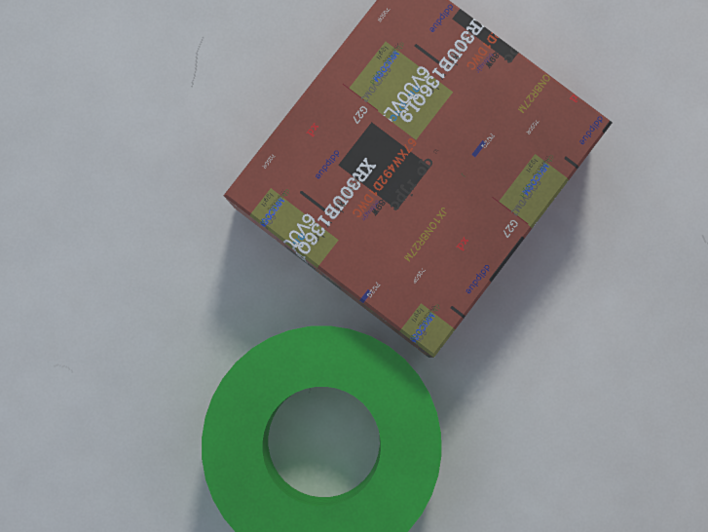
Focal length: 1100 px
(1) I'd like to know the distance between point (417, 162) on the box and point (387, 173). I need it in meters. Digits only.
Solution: 0.009
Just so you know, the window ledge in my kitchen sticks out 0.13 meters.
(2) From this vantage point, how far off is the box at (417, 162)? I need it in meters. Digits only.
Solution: 0.295
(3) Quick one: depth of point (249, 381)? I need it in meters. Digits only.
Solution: 0.299
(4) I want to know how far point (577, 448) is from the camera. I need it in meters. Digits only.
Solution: 0.316
